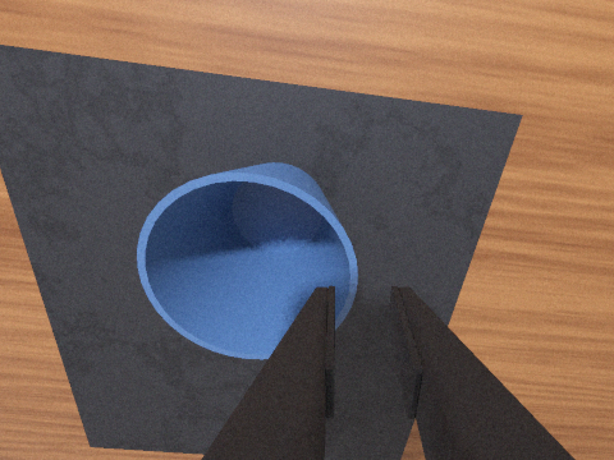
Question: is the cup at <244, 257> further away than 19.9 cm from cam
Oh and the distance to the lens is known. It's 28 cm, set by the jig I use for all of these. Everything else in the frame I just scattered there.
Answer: Yes

